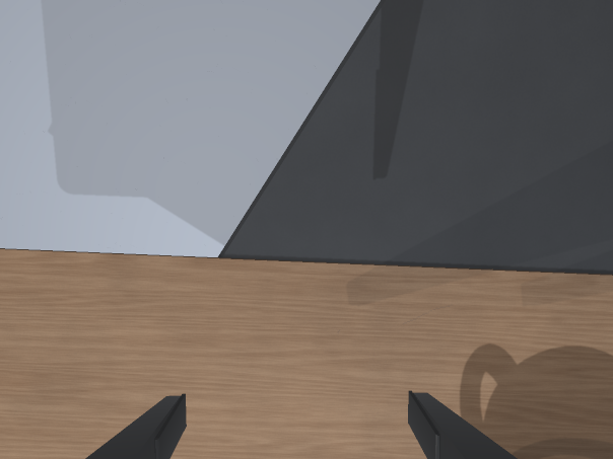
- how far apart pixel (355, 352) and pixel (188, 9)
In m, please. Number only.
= 0.883
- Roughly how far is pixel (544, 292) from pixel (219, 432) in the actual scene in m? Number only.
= 0.183
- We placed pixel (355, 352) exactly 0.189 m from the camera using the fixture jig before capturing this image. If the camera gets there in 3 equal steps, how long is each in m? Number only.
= 0.063
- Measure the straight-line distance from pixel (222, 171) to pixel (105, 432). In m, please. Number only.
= 0.734
